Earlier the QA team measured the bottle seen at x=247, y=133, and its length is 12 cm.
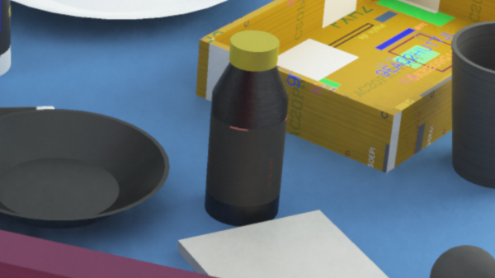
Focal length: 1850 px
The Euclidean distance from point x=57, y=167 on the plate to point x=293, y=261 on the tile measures 18 cm.
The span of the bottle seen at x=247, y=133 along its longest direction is 12 cm.
